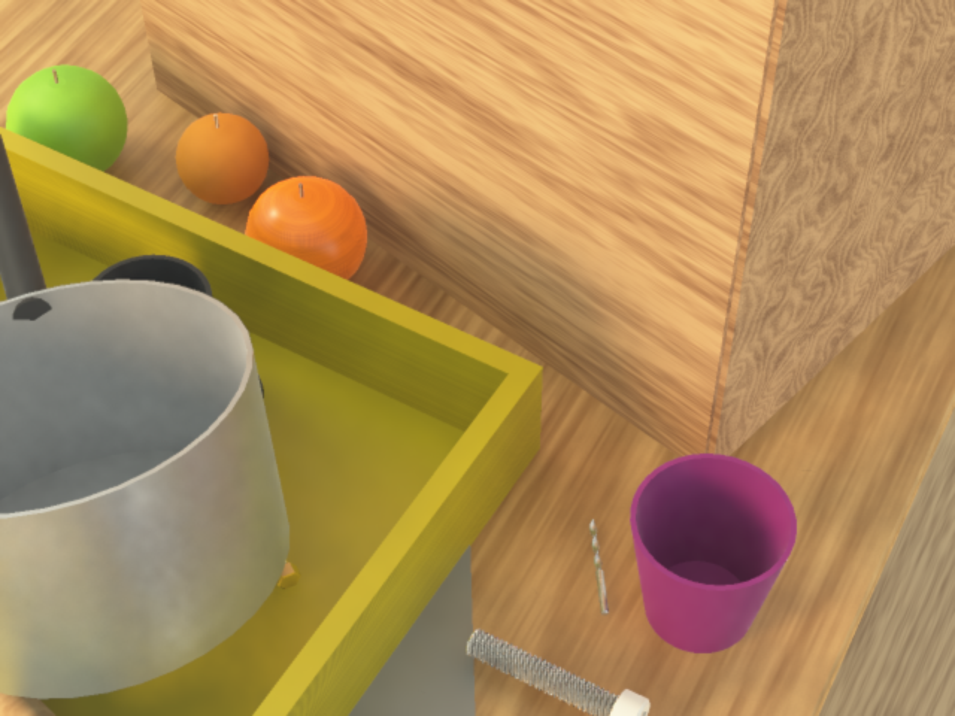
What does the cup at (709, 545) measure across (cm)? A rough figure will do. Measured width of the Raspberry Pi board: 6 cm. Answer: 8 cm
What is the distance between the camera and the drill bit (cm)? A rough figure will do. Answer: 98 cm
